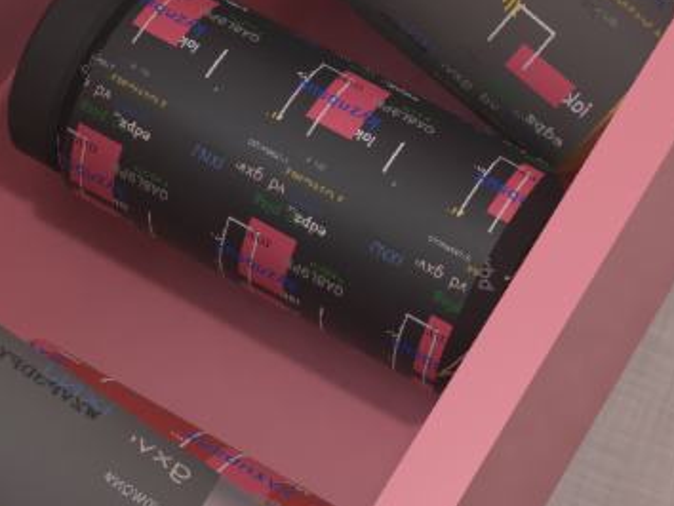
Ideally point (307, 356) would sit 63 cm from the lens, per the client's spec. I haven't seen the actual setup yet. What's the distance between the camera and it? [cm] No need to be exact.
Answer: 56 cm
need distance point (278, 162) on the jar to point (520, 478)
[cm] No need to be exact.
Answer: 11 cm
